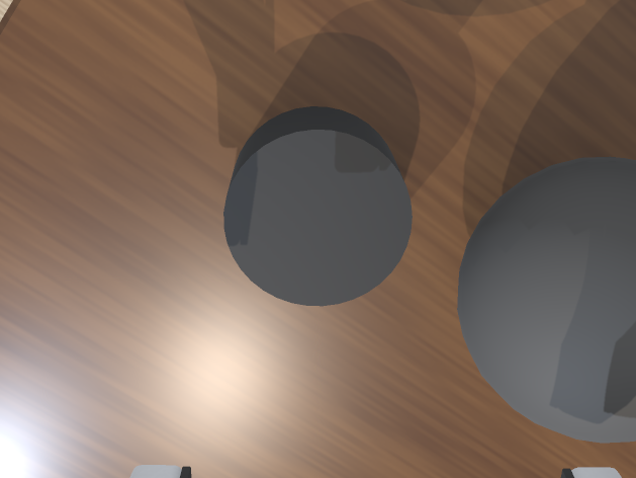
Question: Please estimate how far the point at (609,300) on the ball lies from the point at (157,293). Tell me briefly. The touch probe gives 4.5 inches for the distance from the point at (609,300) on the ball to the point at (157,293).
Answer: 4.5 inches

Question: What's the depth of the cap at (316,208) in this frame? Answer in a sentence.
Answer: That's 6.5 inches.

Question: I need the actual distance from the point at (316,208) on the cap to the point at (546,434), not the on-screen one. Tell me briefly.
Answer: 4.3 inches

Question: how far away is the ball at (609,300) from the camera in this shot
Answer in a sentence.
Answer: That's 5.3 inches.

